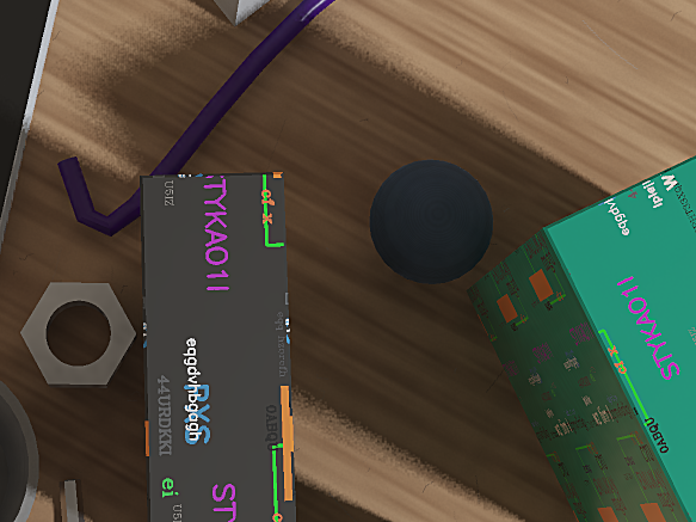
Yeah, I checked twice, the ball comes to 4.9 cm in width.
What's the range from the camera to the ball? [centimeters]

100.6cm

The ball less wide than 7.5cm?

Yes

